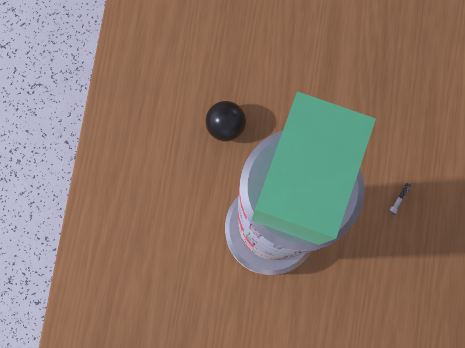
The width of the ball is 3.8 centimeters.
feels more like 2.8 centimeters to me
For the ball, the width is 3.8 centimeters.
